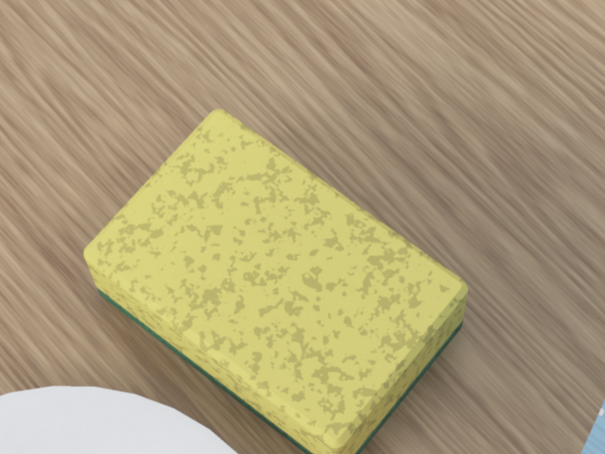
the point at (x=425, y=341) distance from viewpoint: 46.1 centimetres.
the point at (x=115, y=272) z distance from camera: 47.2 centimetres.
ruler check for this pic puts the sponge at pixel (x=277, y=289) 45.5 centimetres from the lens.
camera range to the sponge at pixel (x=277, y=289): 45.5 centimetres.
